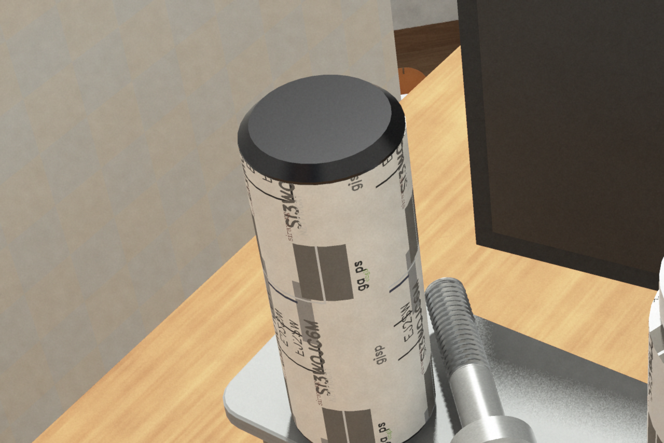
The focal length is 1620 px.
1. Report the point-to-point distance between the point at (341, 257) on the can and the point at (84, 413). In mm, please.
360
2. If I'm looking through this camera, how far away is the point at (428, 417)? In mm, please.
577
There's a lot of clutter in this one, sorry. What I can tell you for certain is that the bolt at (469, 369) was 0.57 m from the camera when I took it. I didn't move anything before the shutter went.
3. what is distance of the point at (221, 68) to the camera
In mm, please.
1273
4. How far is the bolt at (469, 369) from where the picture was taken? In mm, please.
570
